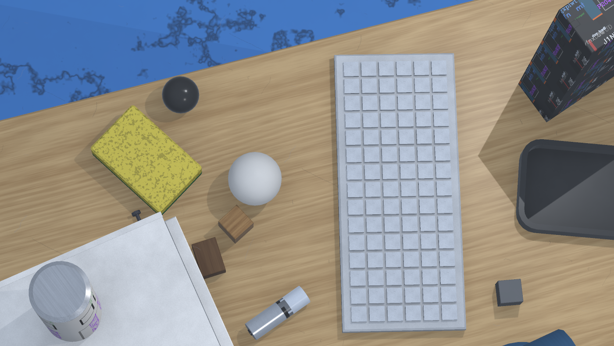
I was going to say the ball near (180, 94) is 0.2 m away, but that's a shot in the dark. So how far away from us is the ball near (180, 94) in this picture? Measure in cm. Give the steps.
Real span ≈ 3.9 cm
Edge pixels: (162, 94), (198, 94)
Apparent span = 198 - 162 = 36 px
Focal length ≈ 1850 px
Depth = focal length * real span / apparent span = 1850 * 3.9 / 36 = 200.4 cm
